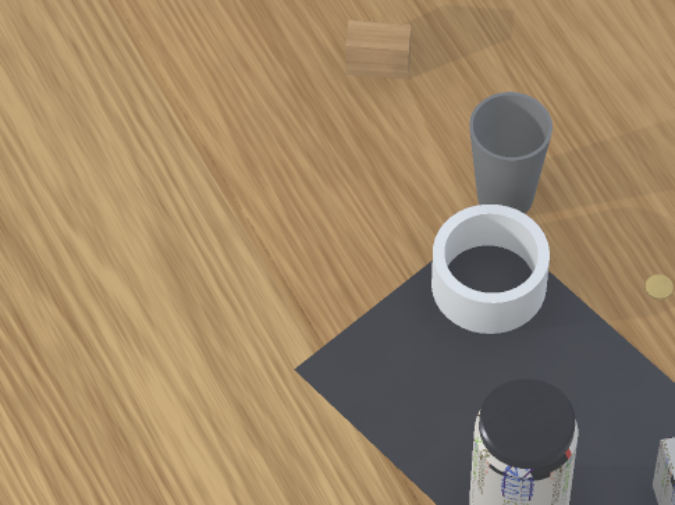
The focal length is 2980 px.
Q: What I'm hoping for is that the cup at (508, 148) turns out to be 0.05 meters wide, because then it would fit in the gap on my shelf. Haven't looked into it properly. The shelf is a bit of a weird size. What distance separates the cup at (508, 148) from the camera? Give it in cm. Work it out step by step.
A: Actual size ~ 6.0 cm
Opposite edges: (472, 142), (544, 158)
Apparent size = sqrt((544 - 472)**2 + (158 - 142)**2) = 74 px
Depth = focal length * actual size / apparent size = 2980 * 6.0 / 74 = 241.6 cm
